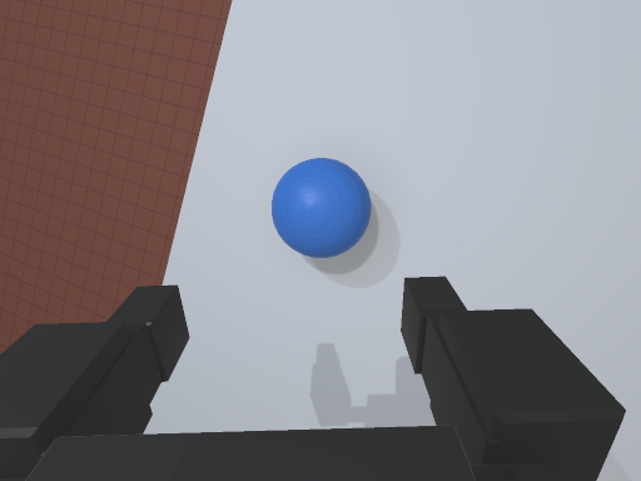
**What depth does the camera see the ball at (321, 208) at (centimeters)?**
The depth at the ball at (321, 208) is 20.9 cm.

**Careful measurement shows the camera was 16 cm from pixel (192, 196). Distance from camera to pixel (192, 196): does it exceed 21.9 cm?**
No.

